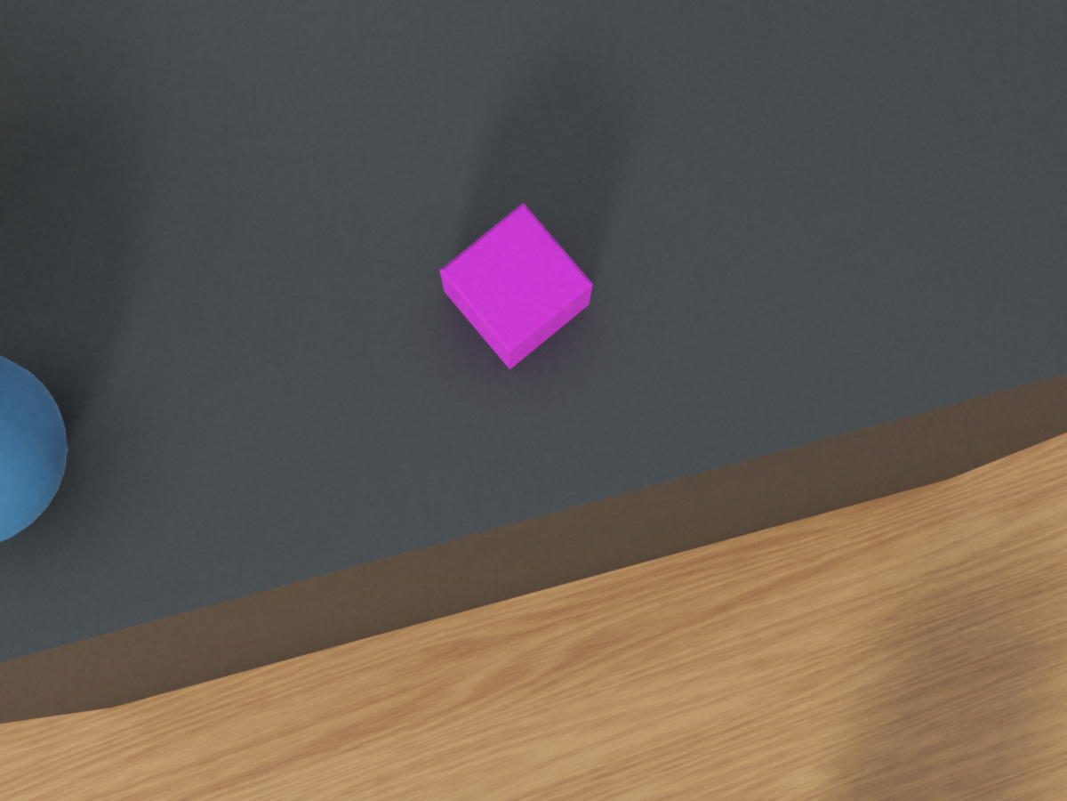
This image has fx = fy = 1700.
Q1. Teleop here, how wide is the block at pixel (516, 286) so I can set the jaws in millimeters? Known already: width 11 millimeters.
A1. 11

